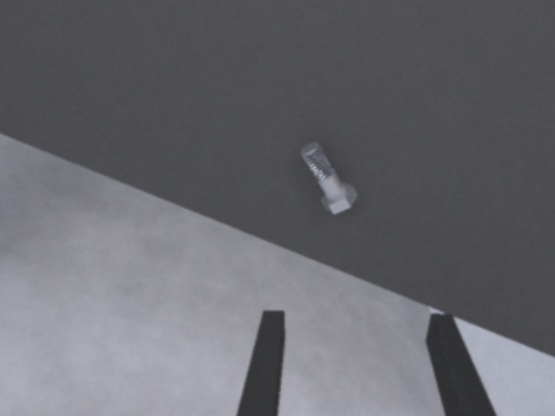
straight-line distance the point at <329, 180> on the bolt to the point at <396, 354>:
618 mm
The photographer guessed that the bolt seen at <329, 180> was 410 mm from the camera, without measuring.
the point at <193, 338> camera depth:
564 mm
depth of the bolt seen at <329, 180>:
159 mm
